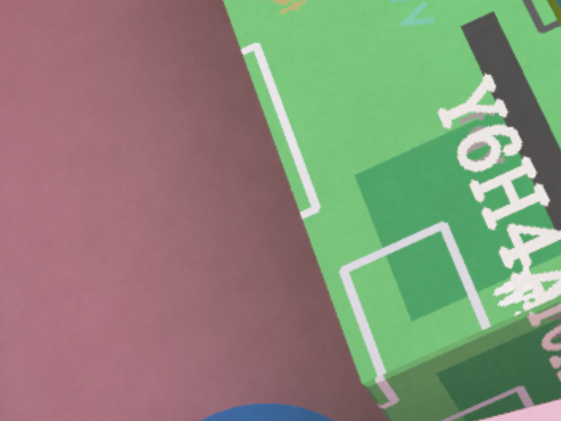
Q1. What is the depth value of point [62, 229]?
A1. approx. 47.3 cm

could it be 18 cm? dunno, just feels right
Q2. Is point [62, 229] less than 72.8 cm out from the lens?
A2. yes

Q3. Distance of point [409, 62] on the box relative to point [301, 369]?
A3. approx. 9 cm

